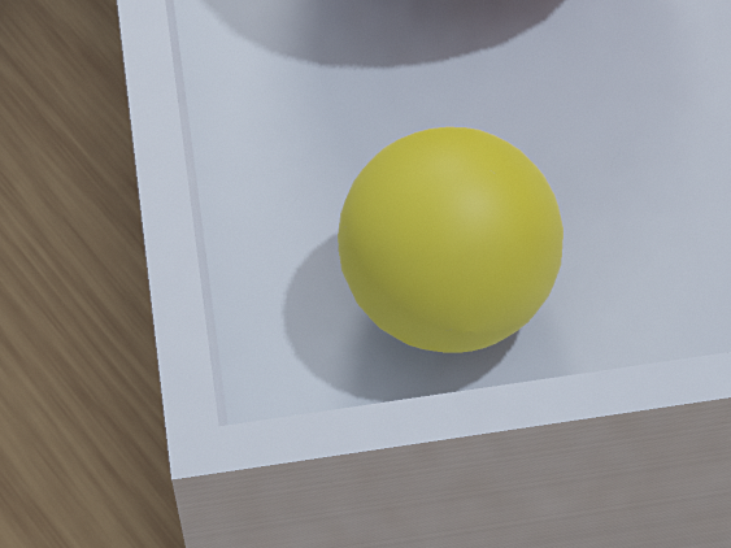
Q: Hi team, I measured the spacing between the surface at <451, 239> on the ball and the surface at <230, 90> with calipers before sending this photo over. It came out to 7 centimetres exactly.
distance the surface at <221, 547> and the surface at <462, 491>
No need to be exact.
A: It comes to 3 centimetres.
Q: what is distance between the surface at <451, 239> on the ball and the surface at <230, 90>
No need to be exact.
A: It's 7 centimetres, as stated.
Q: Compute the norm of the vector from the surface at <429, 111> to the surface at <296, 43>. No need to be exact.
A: I get 3 centimetres.
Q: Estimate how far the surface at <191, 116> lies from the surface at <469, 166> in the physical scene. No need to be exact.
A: It comes to 7 centimetres.
